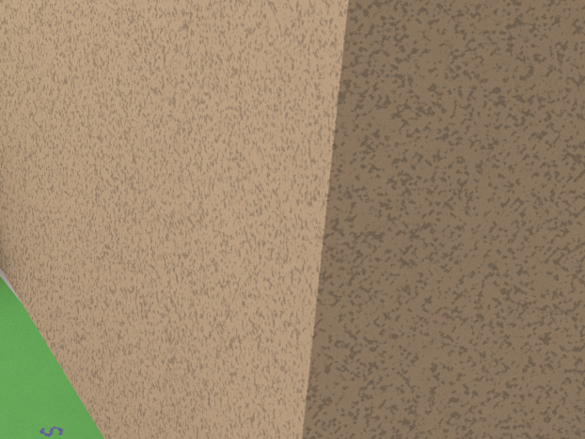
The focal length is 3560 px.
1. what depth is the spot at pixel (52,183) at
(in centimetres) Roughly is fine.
90
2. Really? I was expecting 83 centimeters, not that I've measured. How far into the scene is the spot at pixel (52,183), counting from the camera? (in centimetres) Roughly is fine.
90
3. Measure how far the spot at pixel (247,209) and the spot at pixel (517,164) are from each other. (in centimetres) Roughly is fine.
7
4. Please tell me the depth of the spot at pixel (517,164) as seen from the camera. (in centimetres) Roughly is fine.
73
